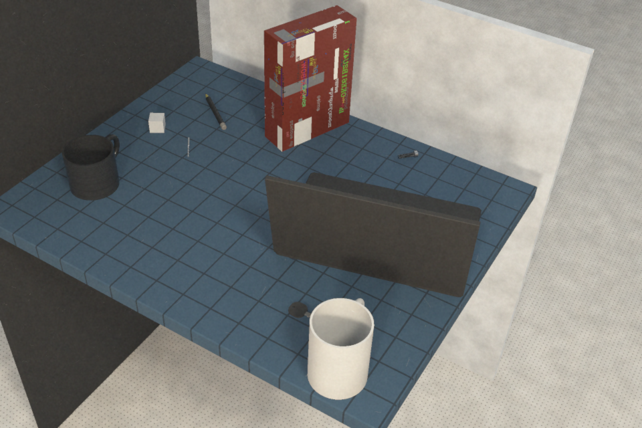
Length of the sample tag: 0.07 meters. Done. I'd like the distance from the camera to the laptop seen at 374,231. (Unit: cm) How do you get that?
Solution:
Physical size ≈ 31.0 cm
Endpoints: (268, 205), (472, 253)
Apparent size = √((472 − 268)² + (253 − 205)²) = 210 px
Focal length ≈ 820 px
Depth = focal length × physical size / apparent size = 820 × 31.0 / 210 = 121.0 cm
